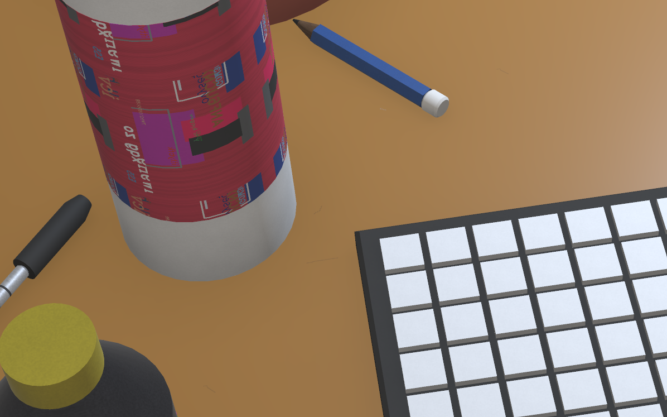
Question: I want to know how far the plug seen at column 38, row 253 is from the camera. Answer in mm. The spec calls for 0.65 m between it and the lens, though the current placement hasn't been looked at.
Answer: Roughly 695 mm.

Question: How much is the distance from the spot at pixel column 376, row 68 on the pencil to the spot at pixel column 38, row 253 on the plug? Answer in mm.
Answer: Around 172 mm, point to point.

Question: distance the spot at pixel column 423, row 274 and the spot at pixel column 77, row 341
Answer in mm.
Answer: Roughly 199 mm in a straight line.

